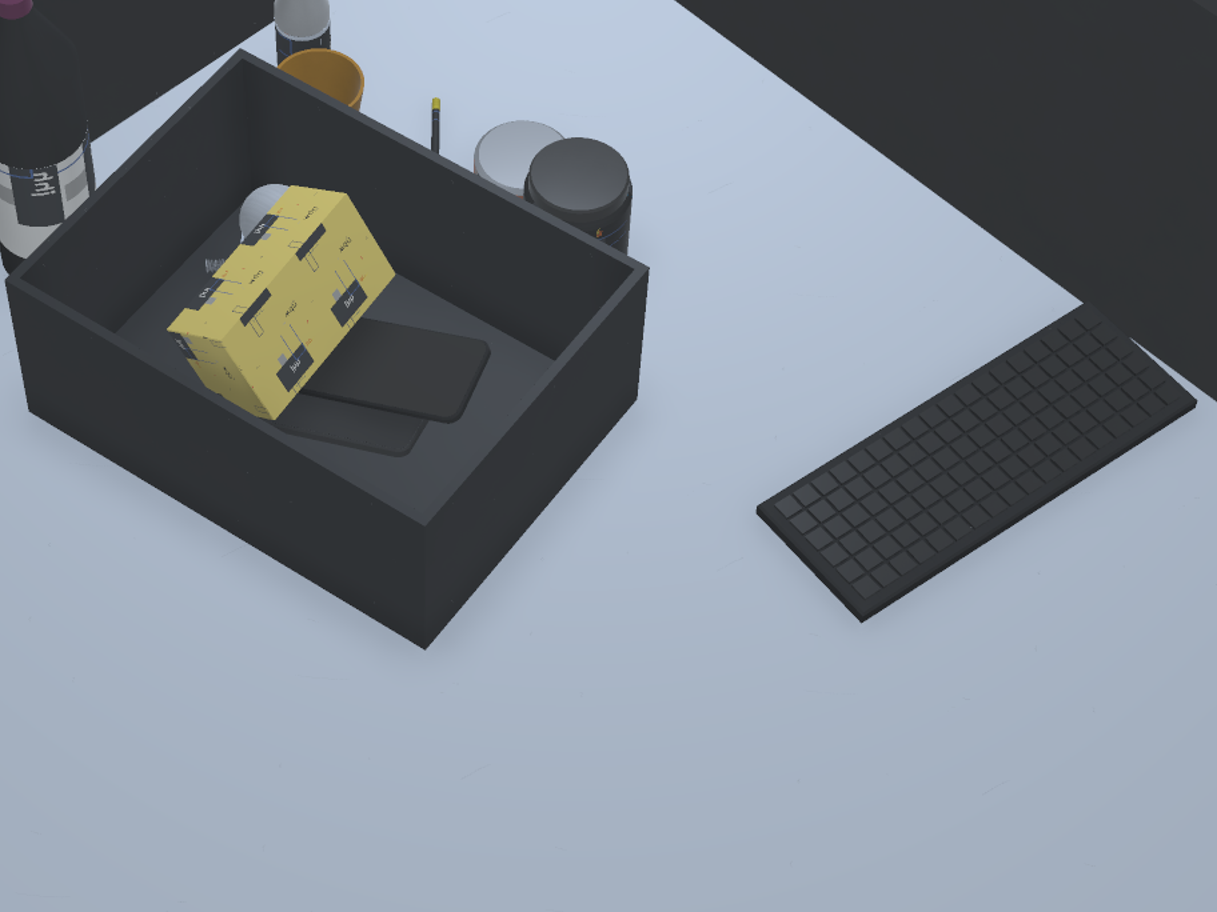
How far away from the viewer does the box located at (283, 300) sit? Around 2.28 m.
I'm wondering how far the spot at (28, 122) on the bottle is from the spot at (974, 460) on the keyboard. Around 0.8 m.
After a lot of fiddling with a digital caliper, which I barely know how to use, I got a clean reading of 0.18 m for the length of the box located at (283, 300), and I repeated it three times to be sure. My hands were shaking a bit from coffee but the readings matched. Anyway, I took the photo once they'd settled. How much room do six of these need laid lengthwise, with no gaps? 1.08 m.
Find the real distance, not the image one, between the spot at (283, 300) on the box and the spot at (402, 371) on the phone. Around 0.12 m.
